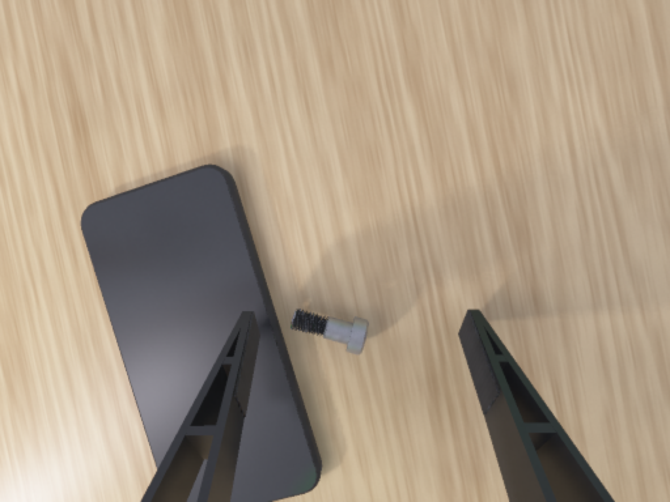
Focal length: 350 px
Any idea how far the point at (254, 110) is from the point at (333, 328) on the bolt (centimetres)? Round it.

Looks like 10 centimeters.

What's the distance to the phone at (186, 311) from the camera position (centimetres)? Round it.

Around 16 centimeters.

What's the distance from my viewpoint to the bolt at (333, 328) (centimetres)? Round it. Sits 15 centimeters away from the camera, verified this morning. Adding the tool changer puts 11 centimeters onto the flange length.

15 centimeters, going by the figure you gave.

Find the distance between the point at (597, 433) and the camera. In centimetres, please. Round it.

16 centimeters.

